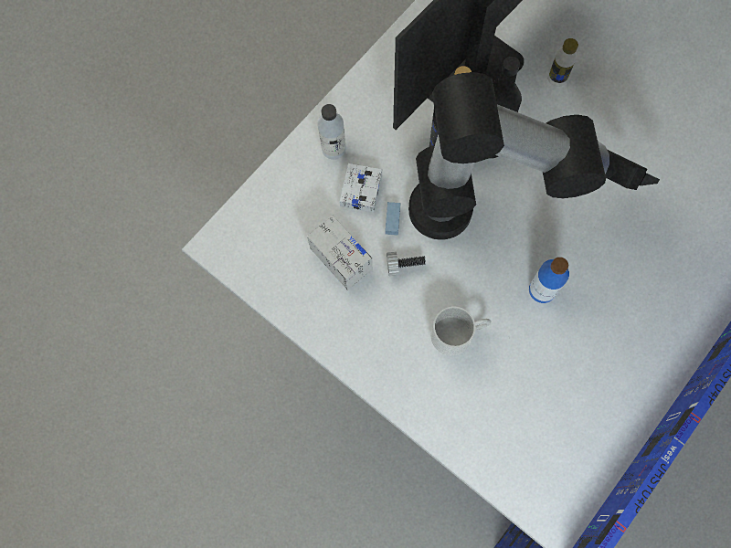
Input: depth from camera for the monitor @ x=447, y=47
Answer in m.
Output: 1.48
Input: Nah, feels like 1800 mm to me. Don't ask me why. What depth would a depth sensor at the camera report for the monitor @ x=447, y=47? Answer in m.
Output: 1.48
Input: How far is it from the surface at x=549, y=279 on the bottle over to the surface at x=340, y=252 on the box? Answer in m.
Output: 0.4
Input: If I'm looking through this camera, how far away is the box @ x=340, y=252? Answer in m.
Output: 1.5
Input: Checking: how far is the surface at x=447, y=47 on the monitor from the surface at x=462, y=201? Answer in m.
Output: 0.31
